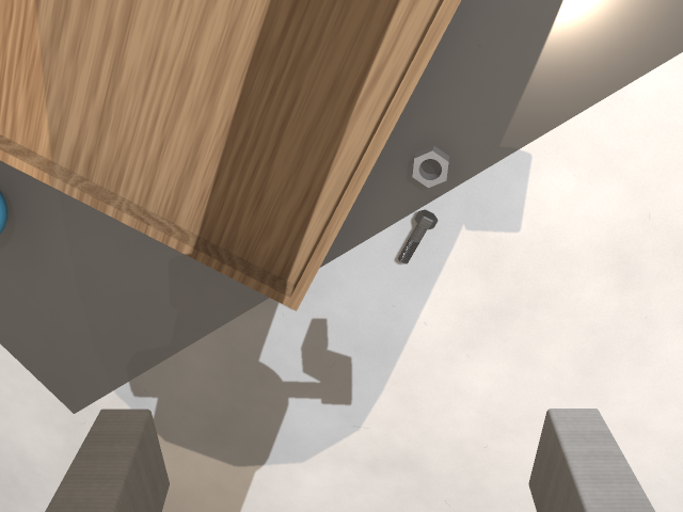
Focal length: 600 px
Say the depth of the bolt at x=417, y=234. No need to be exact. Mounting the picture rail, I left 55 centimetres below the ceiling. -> Approximately 30 centimetres.
